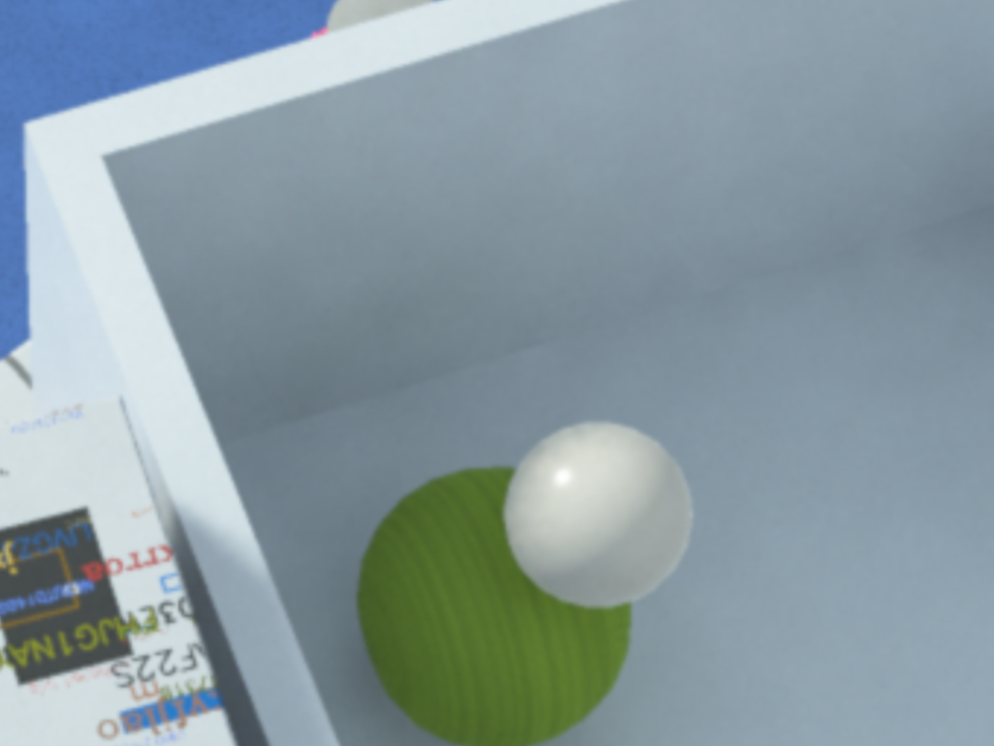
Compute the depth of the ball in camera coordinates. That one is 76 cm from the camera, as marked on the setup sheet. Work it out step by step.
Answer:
Distance from the camera: about 76.0 cm (as stated)
Answer: 76.0 cm
